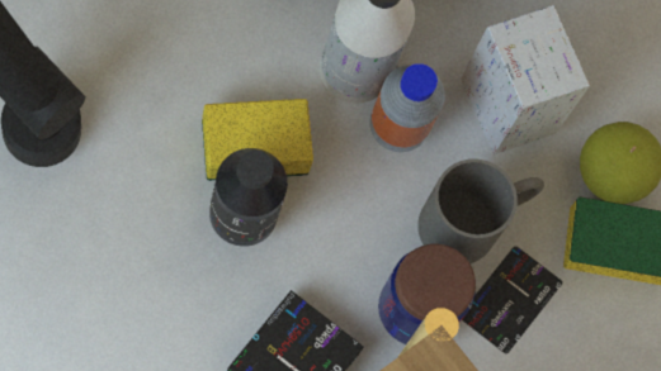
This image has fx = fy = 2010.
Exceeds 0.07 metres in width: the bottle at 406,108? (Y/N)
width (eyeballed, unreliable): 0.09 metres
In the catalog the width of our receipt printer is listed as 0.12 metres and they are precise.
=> N
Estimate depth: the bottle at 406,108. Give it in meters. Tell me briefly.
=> Estimated at 1.73 metres.
